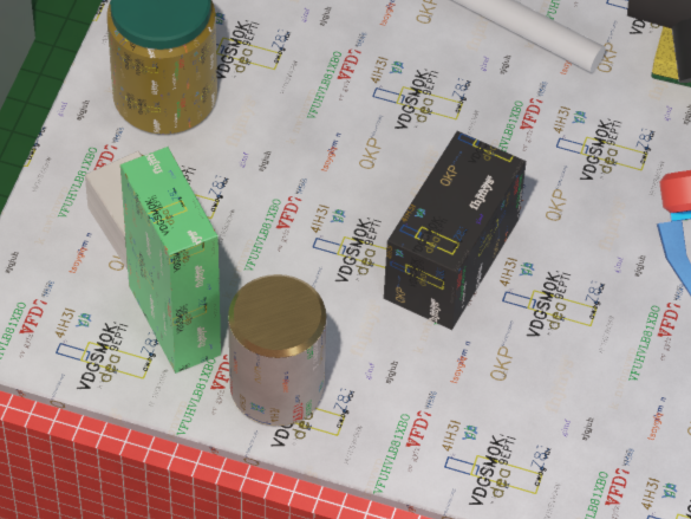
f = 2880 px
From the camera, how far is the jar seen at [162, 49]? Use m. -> 2.29
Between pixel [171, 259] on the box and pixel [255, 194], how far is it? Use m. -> 0.24
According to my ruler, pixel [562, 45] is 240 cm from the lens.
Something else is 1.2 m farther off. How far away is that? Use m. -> 3.6
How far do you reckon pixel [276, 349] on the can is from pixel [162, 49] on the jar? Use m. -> 0.29
